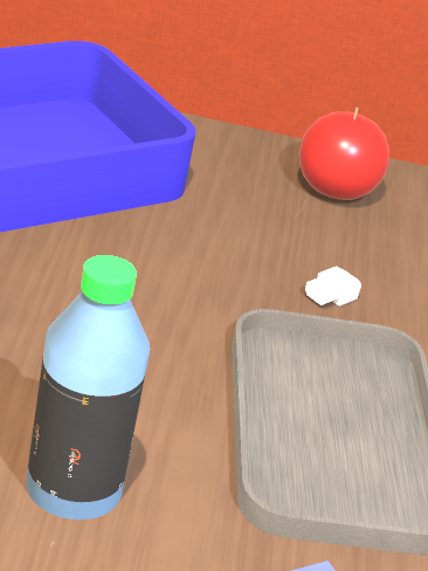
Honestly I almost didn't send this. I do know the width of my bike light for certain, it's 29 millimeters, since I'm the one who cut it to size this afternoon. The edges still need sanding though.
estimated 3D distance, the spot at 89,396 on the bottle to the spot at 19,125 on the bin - 500 millimeters
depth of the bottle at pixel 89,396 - 788 millimeters
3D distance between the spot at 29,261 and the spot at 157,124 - 209 millimeters
